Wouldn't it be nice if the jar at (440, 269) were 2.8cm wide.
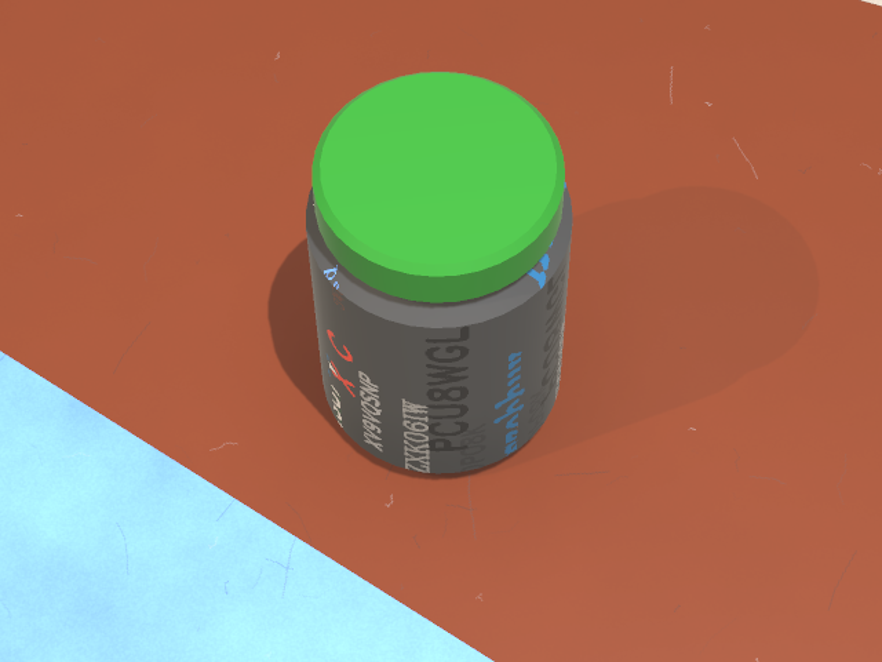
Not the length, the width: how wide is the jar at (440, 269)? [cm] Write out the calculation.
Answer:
Depth ≈ 50.6 cm
Edges: (312, 272), (568, 272)
Size in pixels = 568 − 312 = 256 px
Focal length ≈ 2100 px
True size = depth × size in pixels / focal length = 50.6 × 256 / 2100 = 6.2 cm
